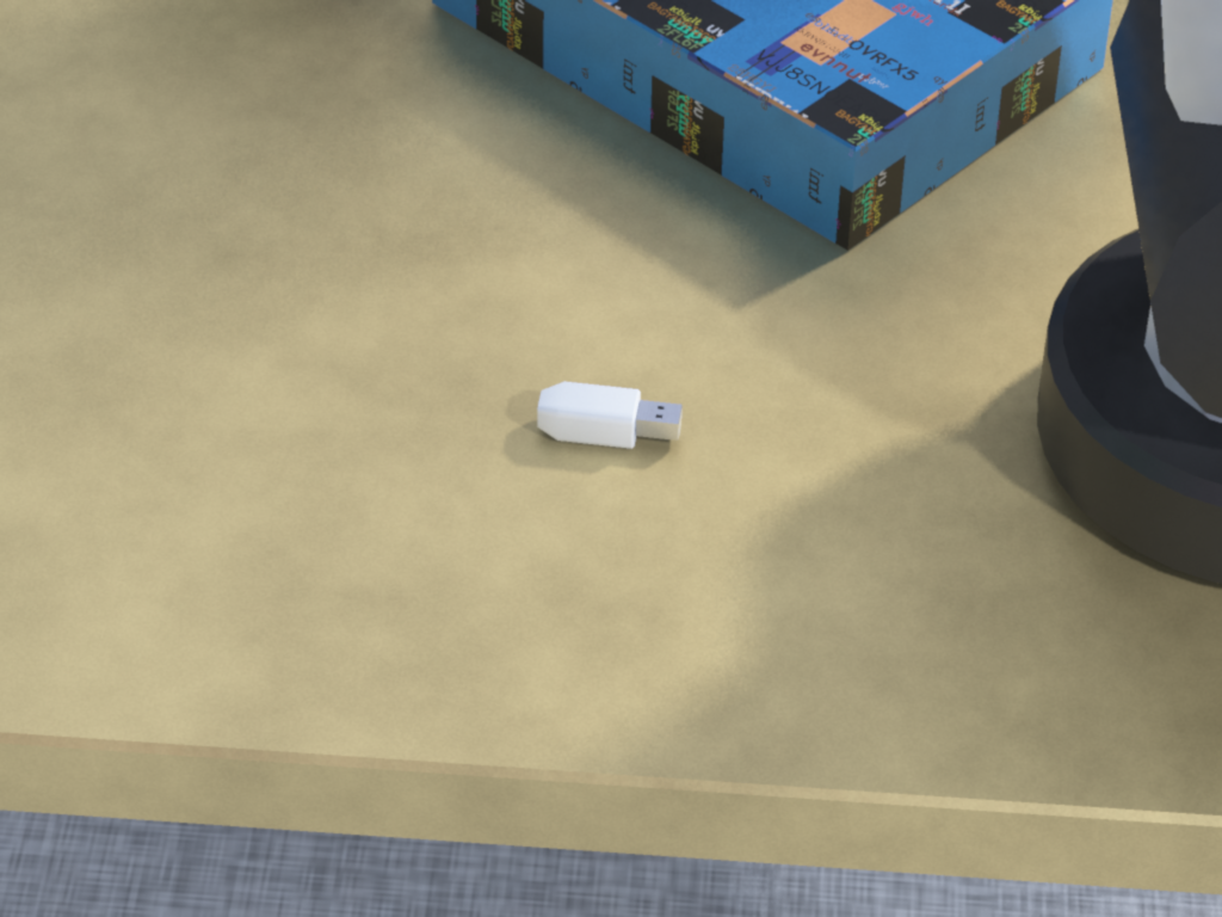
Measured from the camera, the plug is 1 meter away.
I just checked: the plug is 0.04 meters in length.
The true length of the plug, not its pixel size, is 0.04 meters.
